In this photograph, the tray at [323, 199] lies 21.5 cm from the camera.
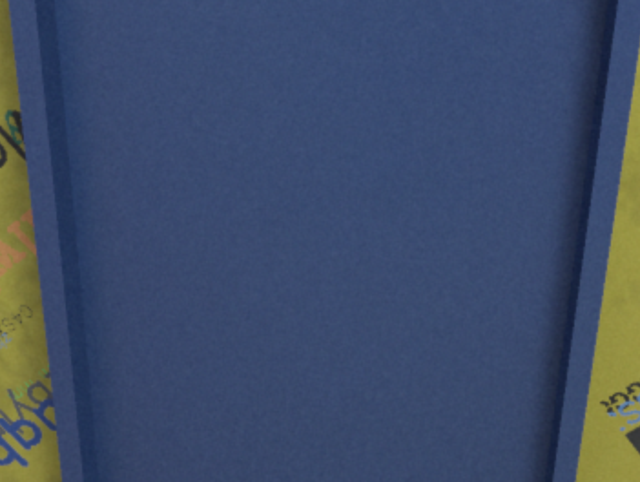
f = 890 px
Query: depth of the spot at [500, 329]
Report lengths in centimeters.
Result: 22.2
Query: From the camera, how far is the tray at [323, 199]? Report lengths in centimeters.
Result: 21.5
